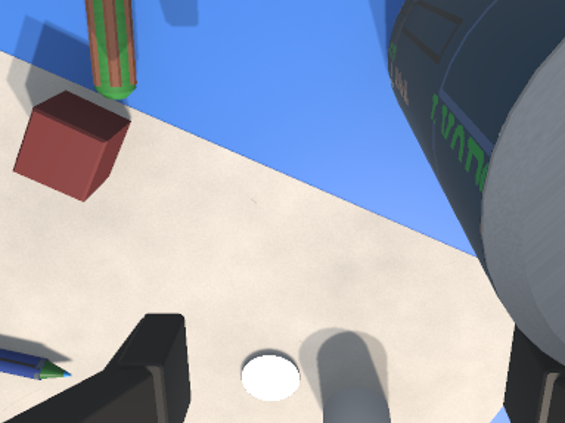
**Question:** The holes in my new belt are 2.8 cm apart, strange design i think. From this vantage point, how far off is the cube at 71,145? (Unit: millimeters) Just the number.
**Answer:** 171

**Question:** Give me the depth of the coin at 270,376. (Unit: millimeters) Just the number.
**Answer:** 237

